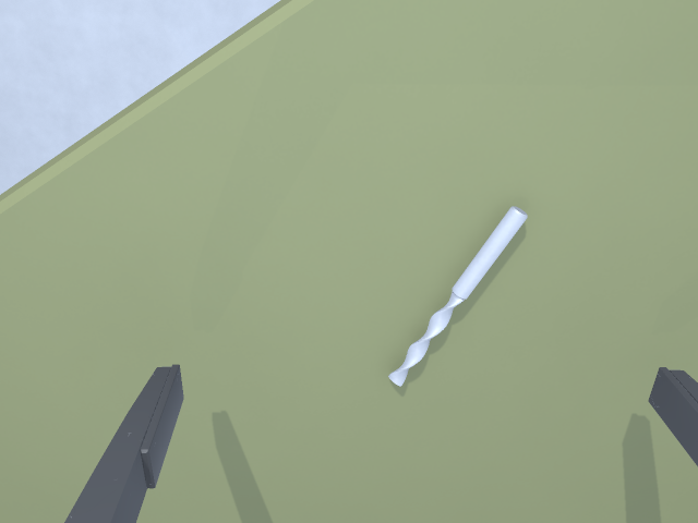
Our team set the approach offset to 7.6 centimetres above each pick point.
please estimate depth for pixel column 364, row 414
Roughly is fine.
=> ~16 centimetres
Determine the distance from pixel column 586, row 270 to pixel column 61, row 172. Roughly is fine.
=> ~12 centimetres
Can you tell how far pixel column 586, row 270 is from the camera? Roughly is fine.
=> ~14 centimetres
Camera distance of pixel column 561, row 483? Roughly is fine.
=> ~17 centimetres
